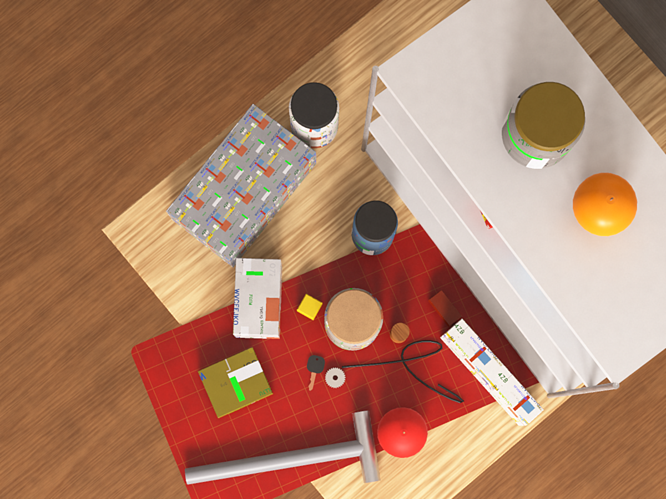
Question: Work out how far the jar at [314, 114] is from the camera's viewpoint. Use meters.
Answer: 2.14 m

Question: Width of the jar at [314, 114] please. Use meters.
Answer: 0.07 m

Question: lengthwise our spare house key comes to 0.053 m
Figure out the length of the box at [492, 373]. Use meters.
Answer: 0.19 m

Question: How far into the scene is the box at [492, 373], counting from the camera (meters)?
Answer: 2.16 m

